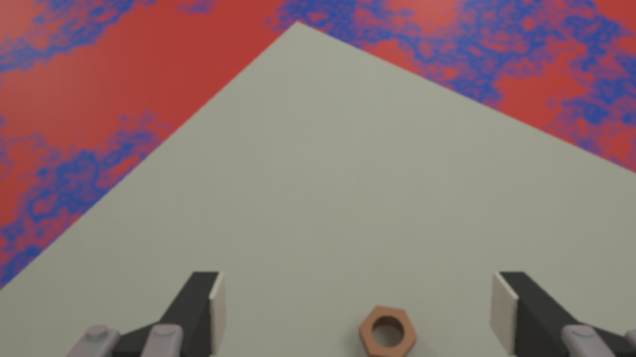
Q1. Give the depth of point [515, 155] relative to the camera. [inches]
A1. It's 10.9 inches away.

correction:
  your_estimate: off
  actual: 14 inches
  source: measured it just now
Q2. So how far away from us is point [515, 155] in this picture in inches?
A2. The answer is 14 inches.

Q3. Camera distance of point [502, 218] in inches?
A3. 13 inches from the camera.

